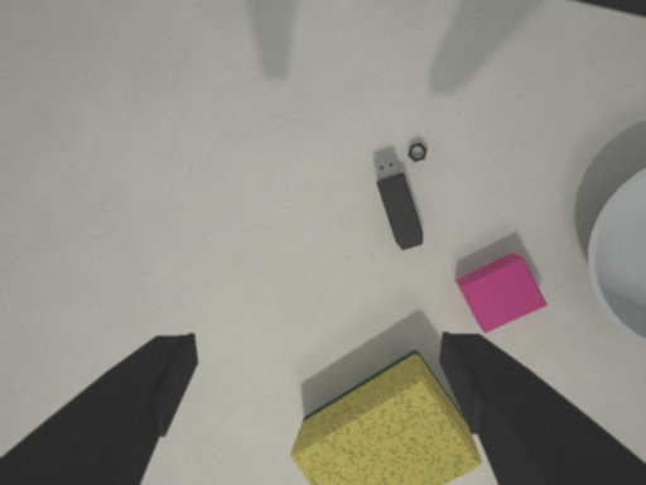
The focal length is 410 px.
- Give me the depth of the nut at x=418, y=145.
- 22.9 centimeters.
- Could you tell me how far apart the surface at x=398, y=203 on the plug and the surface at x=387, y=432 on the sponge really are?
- Around 12.1 centimeters, point to point.
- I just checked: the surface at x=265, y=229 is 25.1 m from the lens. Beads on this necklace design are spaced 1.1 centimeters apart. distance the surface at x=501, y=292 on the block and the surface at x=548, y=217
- That's roughly 5.1 centimeters.
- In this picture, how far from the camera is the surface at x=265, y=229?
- That 25.1 m doesn't fit this picture. I'd estimate 25.1 centimeters.
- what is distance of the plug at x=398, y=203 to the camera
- The camera is 22.9 centimeters from the plug at x=398, y=203.
